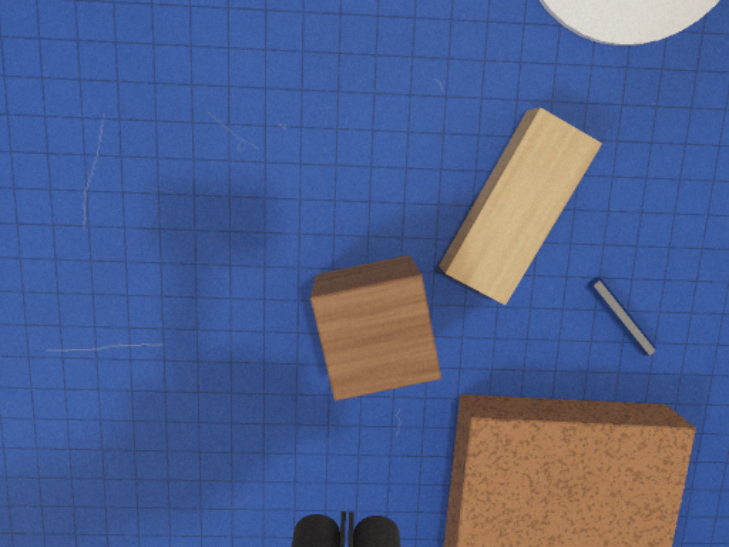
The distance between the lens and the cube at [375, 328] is 23.1 cm.
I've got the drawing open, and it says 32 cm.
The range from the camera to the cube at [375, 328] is 32 cm.
